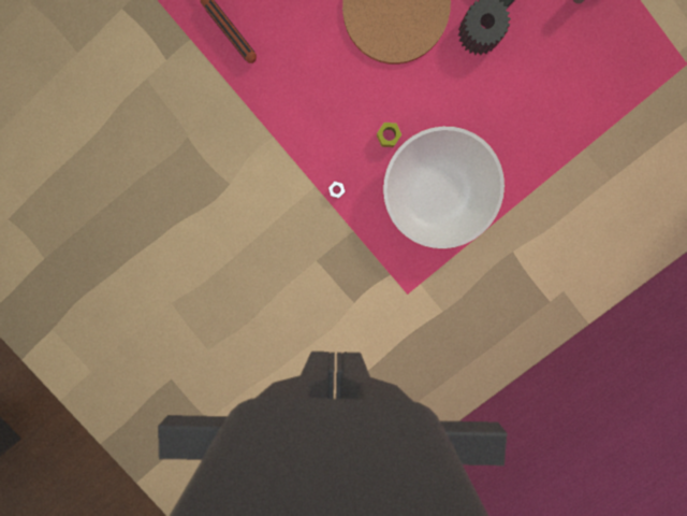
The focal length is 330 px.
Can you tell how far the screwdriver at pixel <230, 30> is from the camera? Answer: 291 millimetres
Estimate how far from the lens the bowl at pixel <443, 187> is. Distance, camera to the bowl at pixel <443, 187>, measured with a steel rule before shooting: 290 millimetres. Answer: 290 millimetres
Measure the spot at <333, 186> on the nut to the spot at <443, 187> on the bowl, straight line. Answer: 97 millimetres
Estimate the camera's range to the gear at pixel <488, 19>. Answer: 270 millimetres
